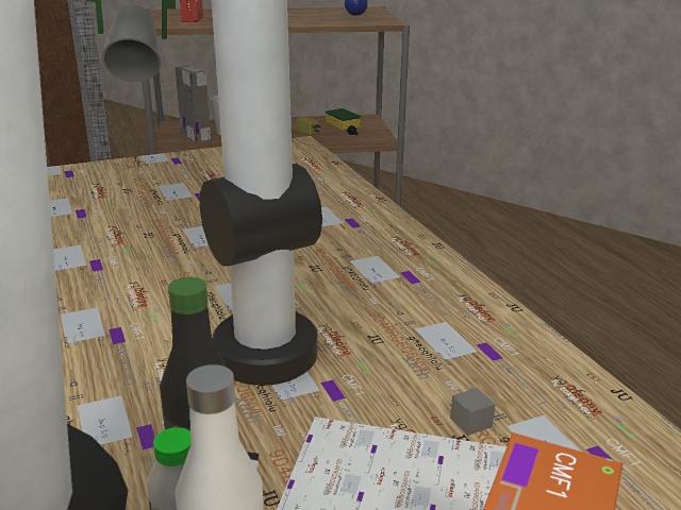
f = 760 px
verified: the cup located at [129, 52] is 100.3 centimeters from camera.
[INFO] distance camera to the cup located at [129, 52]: 100.3 centimeters
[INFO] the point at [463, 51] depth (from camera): 265.7 centimeters
